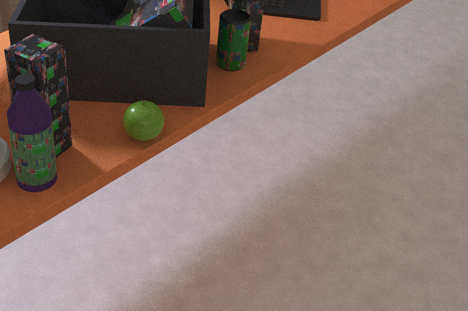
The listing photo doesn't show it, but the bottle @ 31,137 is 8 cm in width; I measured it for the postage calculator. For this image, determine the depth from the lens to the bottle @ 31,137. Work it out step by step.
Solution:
Physical size = 8.0 cm, as given
Edges: (9, 135), (53, 130)
Apparent size = sqrt((53 - 9)**2 + (135 - 130)**2) = 44 px
Focal length ~ 630 px
Distance = focal length * physical size / apparent size = 630 * 8.0 / 44 = 114.5 cm
